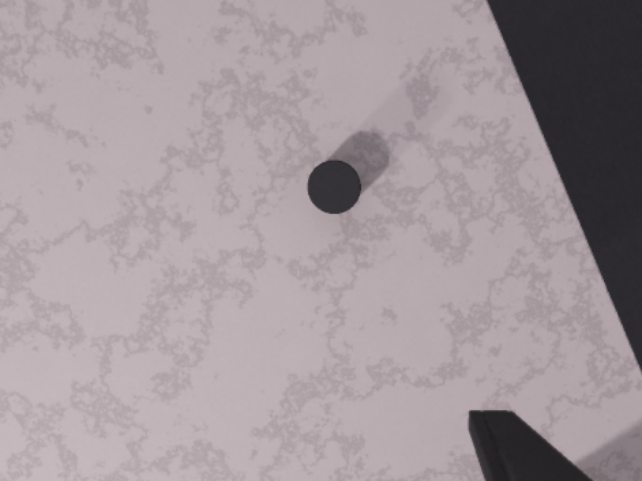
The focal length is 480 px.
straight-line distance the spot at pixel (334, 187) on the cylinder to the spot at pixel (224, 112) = 4.6 inches.
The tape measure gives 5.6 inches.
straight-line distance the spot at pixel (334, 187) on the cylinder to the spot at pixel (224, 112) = 5.6 inches.
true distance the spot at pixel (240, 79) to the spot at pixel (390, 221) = 8 inches.
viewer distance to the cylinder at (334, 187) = 17.1 inches.
